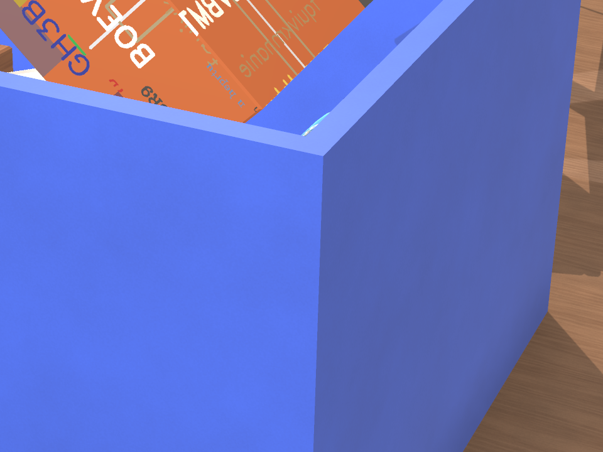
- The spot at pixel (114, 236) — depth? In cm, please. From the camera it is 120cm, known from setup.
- 120cm
